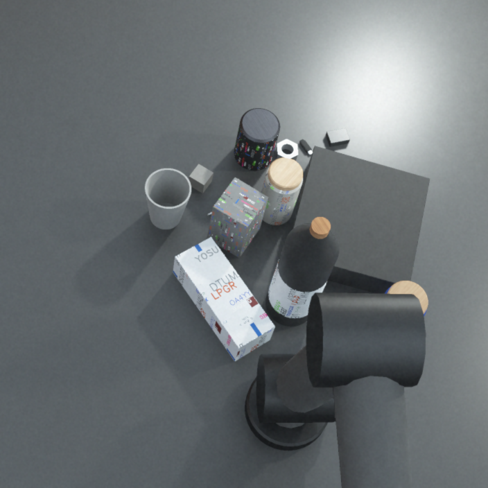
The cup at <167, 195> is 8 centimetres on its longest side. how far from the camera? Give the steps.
Real size = 8.0 cm (your figure)
Edges: (168, 168), (168, 229)
Apparent size = 229 - 168 = 61 px
Focal length ≈ 1030 px
Depth = focal length × real size / apparent size = 1030 × 8.0 / 61 = 135.1 cm
